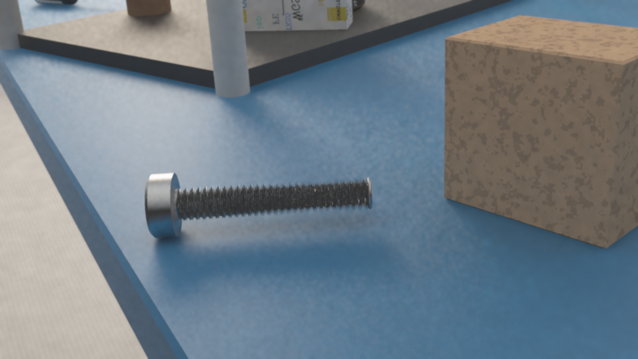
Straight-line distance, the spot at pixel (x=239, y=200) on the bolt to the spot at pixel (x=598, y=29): 5.5 inches.
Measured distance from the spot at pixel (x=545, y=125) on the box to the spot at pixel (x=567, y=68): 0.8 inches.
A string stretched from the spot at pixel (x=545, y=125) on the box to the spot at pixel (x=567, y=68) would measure 0.8 inches.
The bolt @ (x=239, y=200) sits 10.4 inches from the camera.
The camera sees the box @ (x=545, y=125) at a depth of 9.7 inches.
